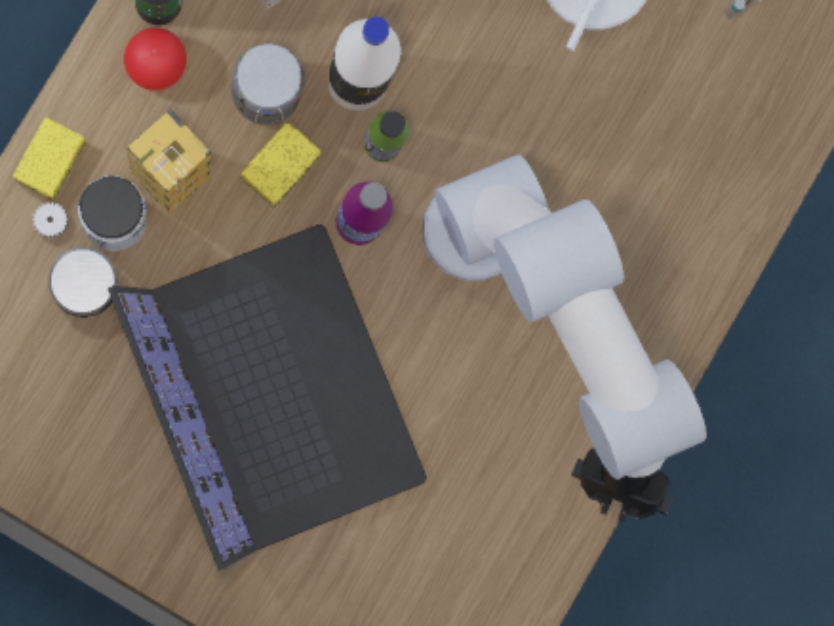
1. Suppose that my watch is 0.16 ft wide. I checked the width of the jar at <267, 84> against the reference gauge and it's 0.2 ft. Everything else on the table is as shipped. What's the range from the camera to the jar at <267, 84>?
6.5 ft
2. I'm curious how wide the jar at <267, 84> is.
0.2 ft
